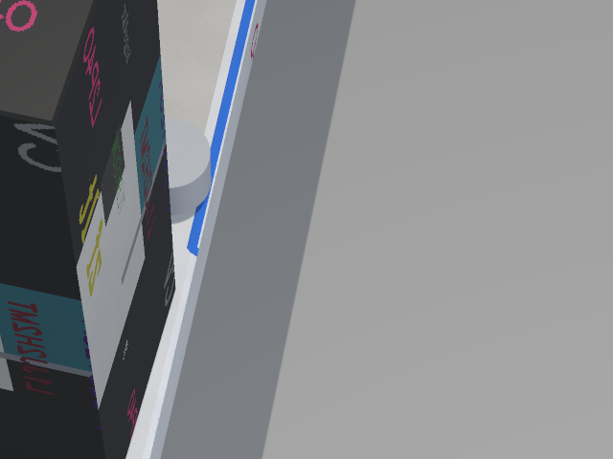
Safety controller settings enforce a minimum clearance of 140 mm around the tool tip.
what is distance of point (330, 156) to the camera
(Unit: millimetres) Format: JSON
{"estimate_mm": 1552}
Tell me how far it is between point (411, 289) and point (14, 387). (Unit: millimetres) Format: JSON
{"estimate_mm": 970}
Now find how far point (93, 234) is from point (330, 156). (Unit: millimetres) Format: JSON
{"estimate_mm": 1075}
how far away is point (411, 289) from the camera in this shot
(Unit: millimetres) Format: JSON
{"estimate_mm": 1497}
